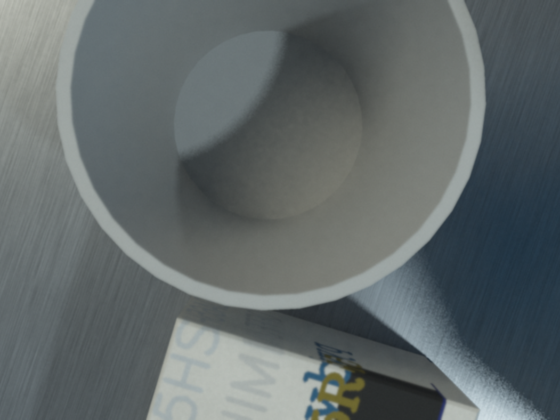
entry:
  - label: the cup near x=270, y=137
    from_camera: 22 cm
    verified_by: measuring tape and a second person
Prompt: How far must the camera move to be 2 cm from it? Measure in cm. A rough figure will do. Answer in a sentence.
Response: That would be 20 cm.

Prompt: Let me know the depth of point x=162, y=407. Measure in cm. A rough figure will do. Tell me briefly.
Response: Depth: 17 cm.

